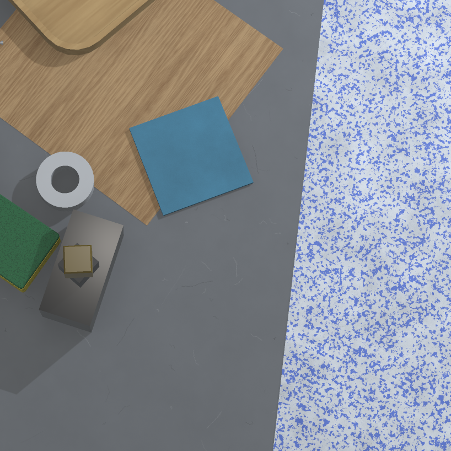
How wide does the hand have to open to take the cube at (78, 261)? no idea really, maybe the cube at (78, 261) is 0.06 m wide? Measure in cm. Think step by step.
Distance from the camera ~ 116.1 cm
Edges: (63, 262), (92, 260)
Size in pixels = sqrt((92 - 63)**2 + (262 - 260)**2) = 29 px
Focal length ~ 1150 px
True size = distance from the camera * size in pixels / focal length = 116.1 * 29 / 1150 = 2.9 cm
